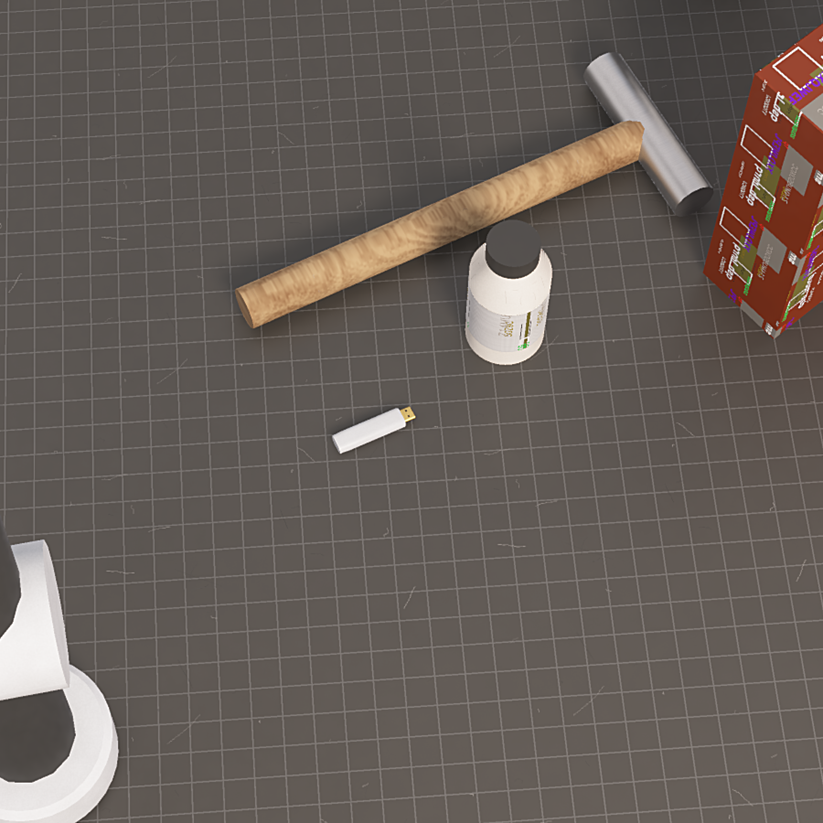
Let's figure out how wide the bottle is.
1.8 inches.

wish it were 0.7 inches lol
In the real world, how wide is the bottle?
1.8 inches.

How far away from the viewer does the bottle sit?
45.9 inches.

